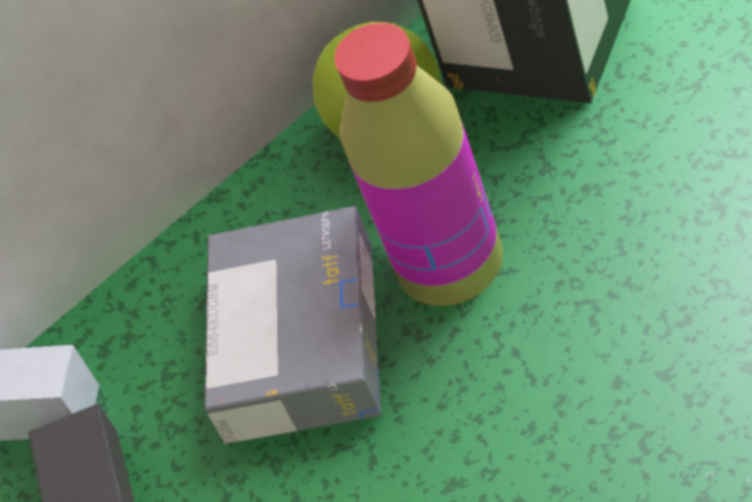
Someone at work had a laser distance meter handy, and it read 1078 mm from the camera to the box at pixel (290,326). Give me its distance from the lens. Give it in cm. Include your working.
Distance from the camera = 107.8 cm, as given
No estimate is needed, so the answer is 107.8 cm.
